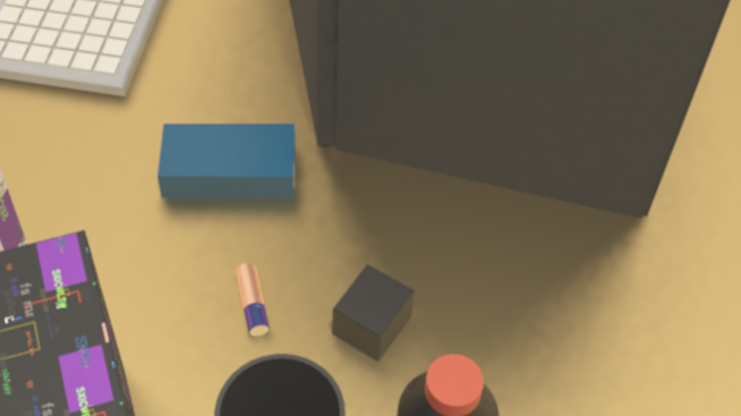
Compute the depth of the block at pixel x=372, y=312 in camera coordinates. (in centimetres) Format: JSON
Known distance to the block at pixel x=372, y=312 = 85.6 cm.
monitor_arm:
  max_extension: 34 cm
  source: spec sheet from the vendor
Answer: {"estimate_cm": 85.6}
